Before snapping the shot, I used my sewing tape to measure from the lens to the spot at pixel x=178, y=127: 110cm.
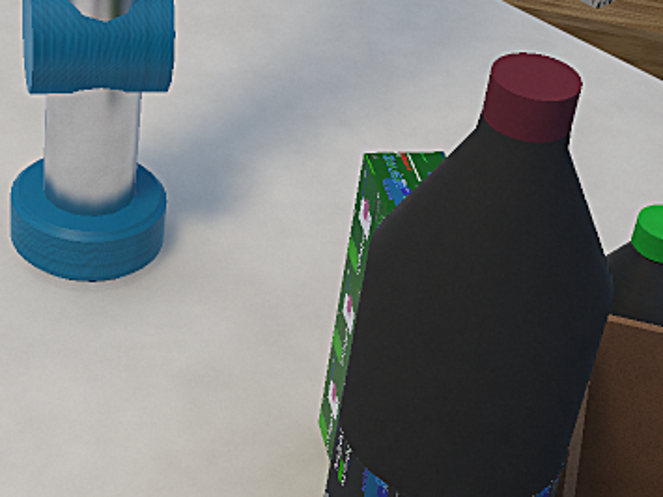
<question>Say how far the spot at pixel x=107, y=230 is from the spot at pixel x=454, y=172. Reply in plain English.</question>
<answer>40.1cm</answer>
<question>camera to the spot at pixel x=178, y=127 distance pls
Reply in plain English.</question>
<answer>From what you told me, 110cm.</answer>
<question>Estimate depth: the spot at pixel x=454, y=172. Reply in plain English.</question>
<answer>It's 57.5cm away.</answer>
